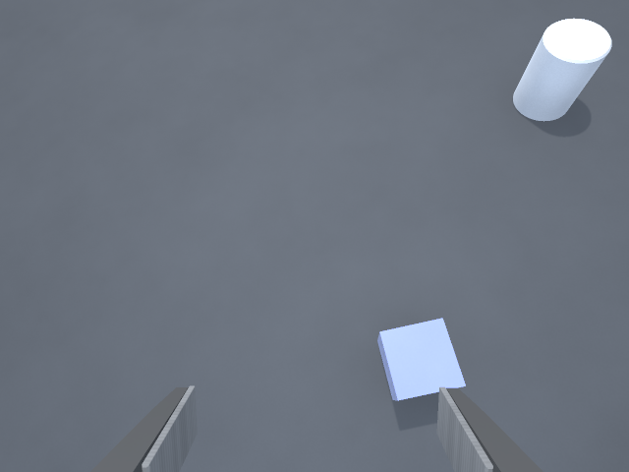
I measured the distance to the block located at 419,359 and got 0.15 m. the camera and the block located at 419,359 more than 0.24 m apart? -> no
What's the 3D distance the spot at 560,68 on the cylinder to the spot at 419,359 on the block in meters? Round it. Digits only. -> 0.16
